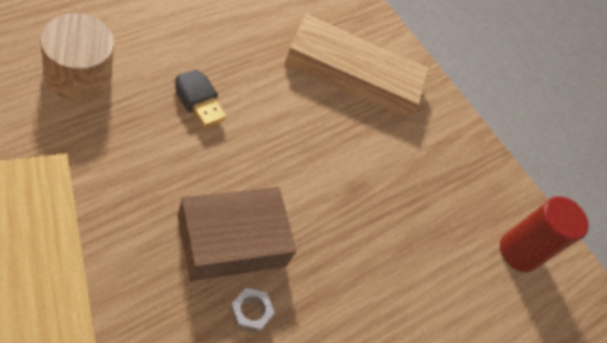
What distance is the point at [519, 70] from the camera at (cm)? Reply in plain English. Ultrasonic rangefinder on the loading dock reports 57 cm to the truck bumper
The camera is 174.1 cm from the point at [519, 70].
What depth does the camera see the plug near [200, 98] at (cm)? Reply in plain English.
Approximately 32.9 cm.
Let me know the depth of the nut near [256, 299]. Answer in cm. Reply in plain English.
It's 29.2 cm away.
